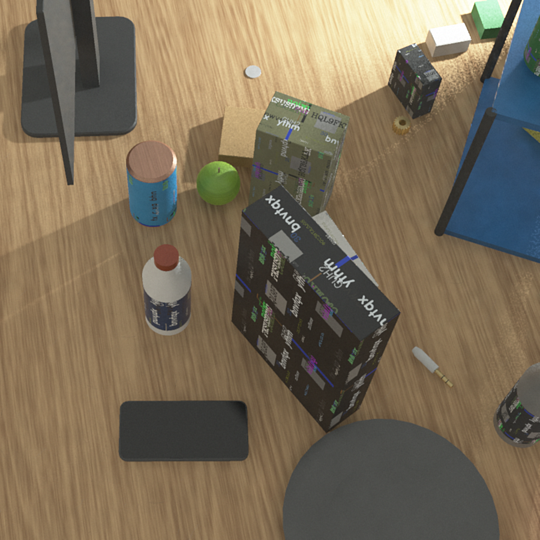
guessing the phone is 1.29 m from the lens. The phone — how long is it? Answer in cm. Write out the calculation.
Depth ~ 129.5 cm
Edges: (119, 430), (247, 430)
Apparent span = 247 - 119 = 128 px
Focal length ~ 1040 px
True span = depth * apparent span / focal length = 129.5 * 128 / 1040 = 15.9 cm
